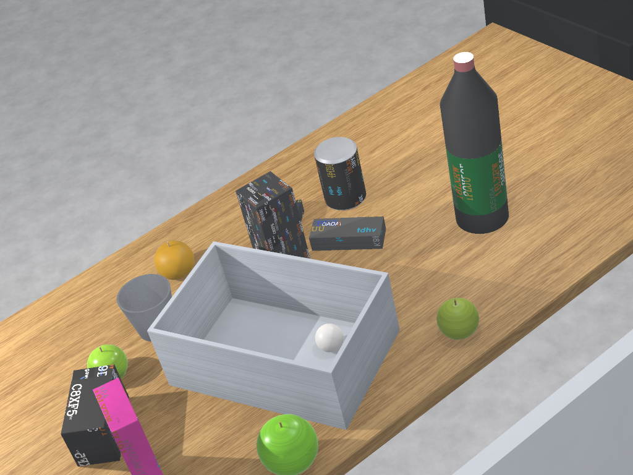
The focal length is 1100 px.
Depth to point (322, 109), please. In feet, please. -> About 11.2 ft.
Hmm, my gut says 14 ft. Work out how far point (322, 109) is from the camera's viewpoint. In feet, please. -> I'd say 11.2 ft.
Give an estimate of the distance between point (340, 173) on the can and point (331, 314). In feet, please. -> I'd say 0.9 ft.
